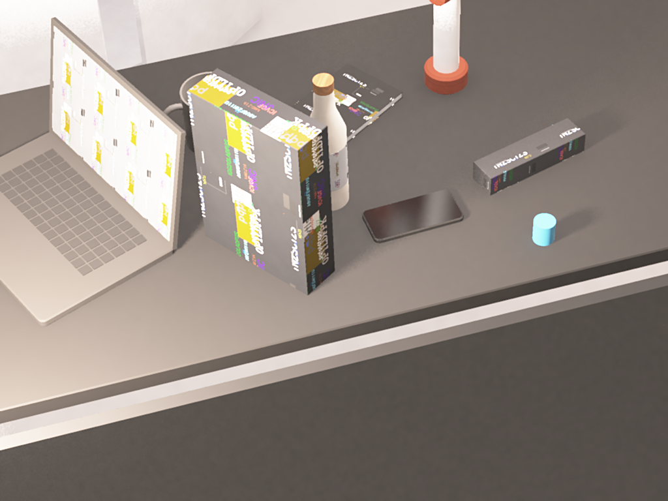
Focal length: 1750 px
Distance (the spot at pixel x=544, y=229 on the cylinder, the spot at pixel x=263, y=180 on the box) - 0.43m.
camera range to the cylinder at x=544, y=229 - 2.54m.
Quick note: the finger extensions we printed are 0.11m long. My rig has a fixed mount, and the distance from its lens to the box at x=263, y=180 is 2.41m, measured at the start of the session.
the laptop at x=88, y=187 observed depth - 2.67m.
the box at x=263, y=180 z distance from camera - 2.41m.
